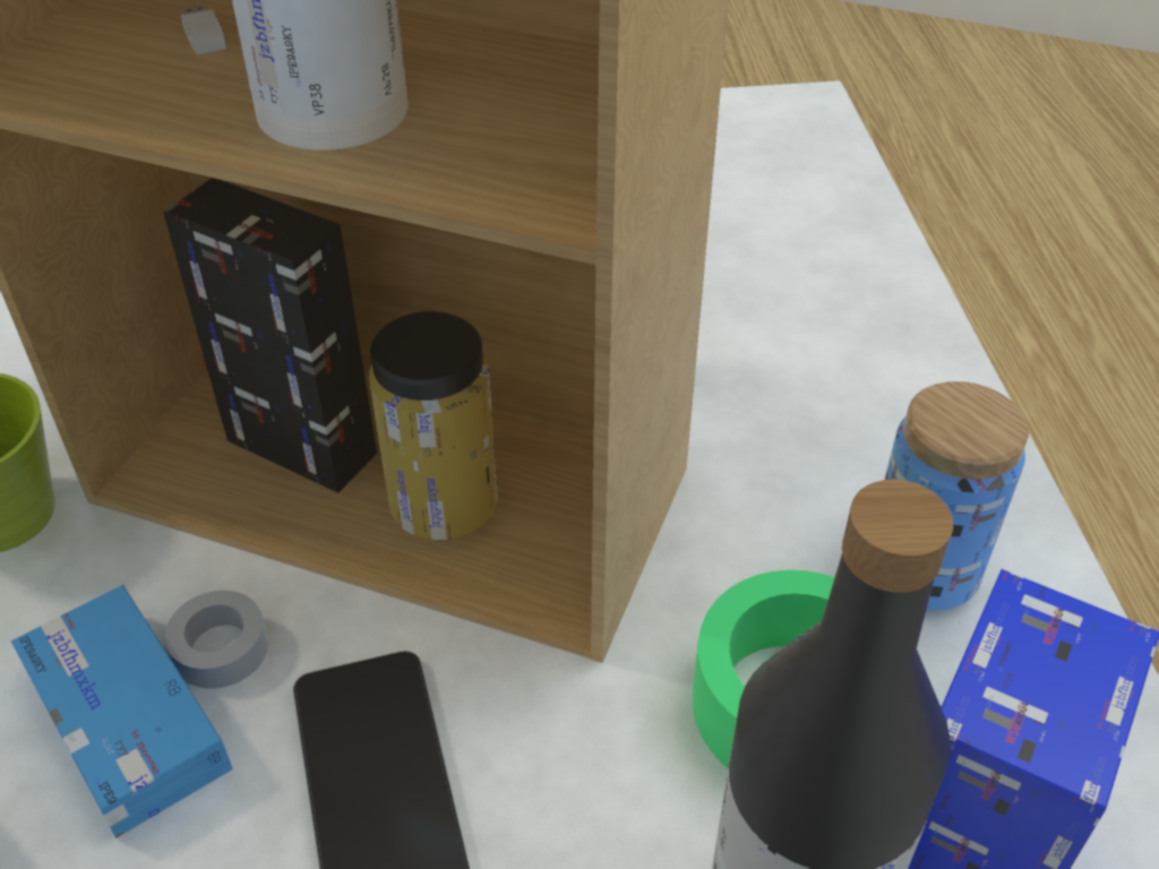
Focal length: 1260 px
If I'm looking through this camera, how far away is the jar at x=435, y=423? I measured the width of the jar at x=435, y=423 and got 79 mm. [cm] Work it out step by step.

Real size ≈ 7.9 cm (as stated)
Opposite edges: (378, 434), (492, 416)
Size in pixels = sqrt((492 - 378)^2 + (434 - 416)^2) = 115 px
Distance = focal length * real size / size in pixels = 1260 * 7.9 / 115 = 86.6 cm
